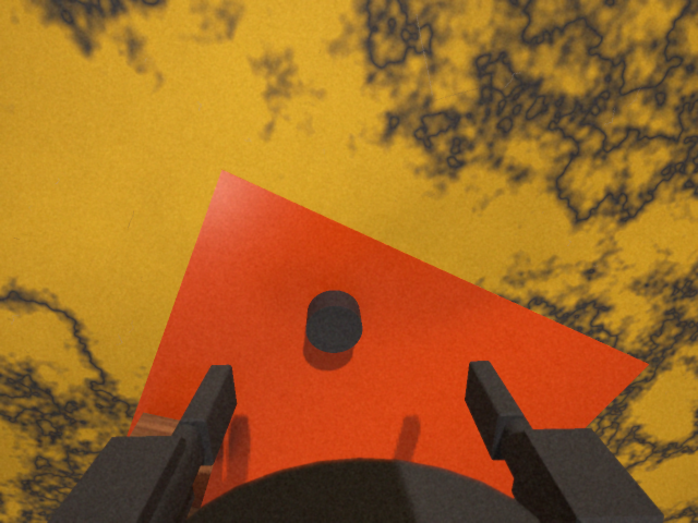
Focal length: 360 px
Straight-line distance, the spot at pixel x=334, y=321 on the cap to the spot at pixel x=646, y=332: 16.2 centimetres.
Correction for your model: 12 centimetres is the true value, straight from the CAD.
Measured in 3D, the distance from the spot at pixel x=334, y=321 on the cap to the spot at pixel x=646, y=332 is 12 centimetres.
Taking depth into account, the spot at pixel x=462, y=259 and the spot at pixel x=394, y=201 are 3.1 centimetres apart.
